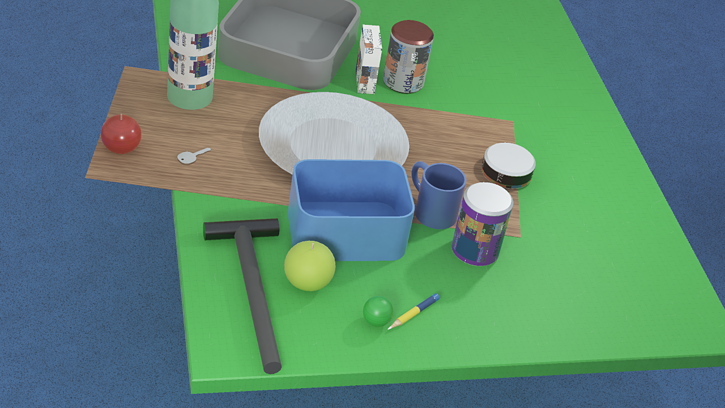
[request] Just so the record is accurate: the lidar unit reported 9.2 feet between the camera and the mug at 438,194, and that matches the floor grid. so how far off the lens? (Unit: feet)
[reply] 9.2 feet
